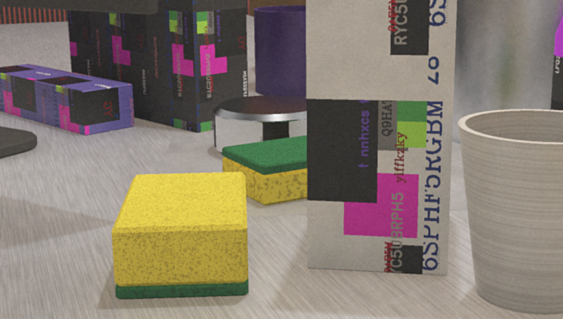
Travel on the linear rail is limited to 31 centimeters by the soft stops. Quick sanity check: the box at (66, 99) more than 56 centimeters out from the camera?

Yes.

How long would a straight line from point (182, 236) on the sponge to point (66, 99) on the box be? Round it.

38 centimeters

